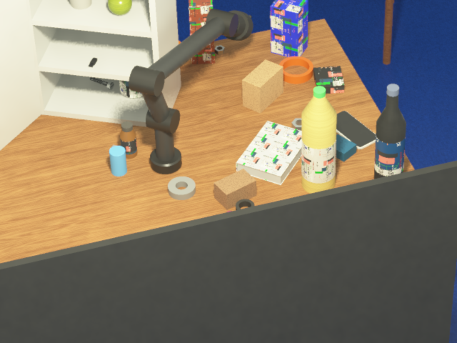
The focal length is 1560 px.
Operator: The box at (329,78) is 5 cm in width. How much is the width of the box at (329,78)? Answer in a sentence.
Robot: The span of the box at (329,78) from edge to edge is 5 cm.
